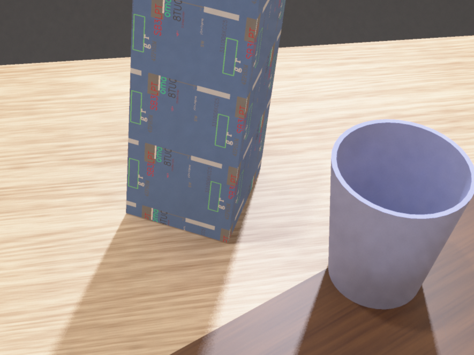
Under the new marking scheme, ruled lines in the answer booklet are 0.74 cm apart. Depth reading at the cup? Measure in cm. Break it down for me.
Real size ≈ 11.2 cm
Edges: (336, 287), (427, 127)
Size in pixels = √((427 − 336)² + (287 − 127)²) = 184 px
Focal length ≈ 980 px
Distance from the camera = focal length × real size ÷ size in pixels = 980 × 11.2 ÷ 184 = 59.7 cm
